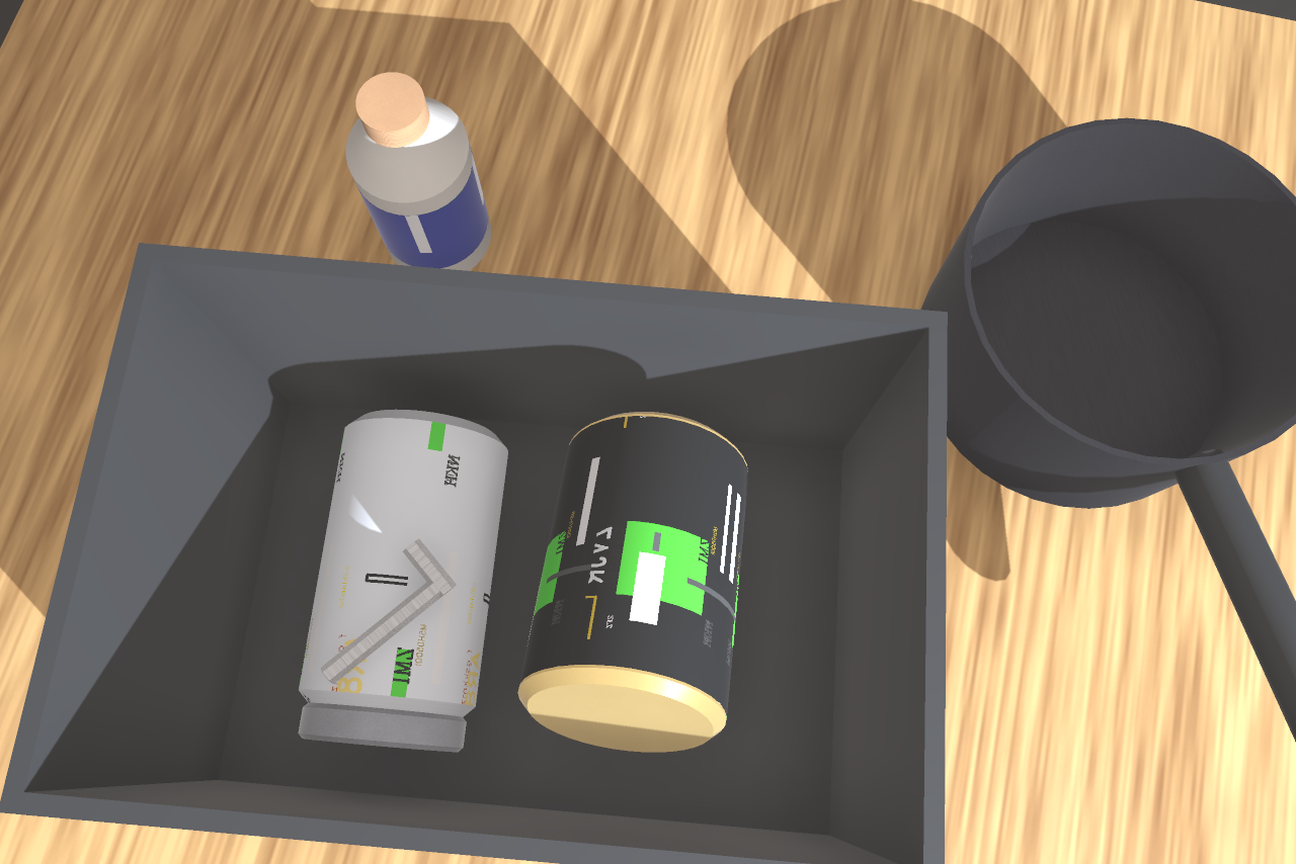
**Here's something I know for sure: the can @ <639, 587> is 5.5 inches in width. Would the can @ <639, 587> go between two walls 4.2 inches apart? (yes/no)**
no

